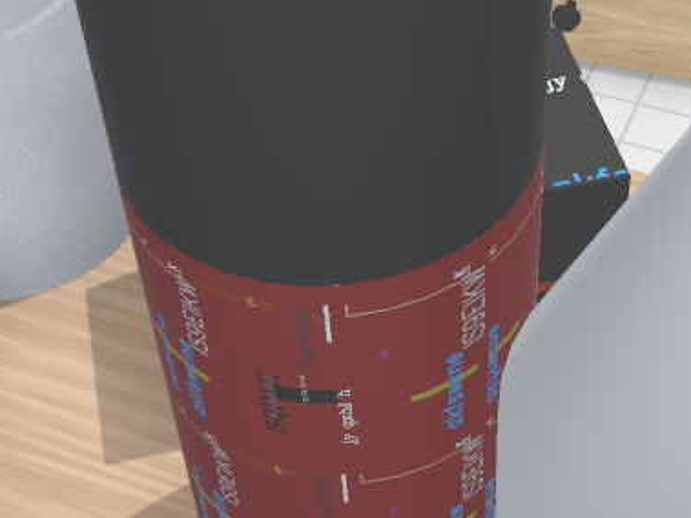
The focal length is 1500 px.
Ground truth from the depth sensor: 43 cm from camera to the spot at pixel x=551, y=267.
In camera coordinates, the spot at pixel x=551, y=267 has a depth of 43 cm.
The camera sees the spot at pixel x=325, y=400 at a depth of 30.1 cm.
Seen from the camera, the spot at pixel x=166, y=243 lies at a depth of 28.5 cm.
